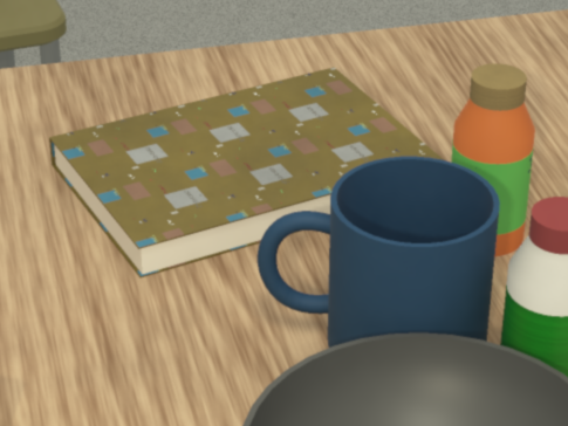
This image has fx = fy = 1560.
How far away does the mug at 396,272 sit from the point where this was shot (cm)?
74.4
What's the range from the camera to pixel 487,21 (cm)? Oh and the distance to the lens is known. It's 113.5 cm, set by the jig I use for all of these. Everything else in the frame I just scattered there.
113.5
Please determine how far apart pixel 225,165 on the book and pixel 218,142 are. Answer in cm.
2.8
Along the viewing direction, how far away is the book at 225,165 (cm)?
92.5
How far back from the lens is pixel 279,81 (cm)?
101.4
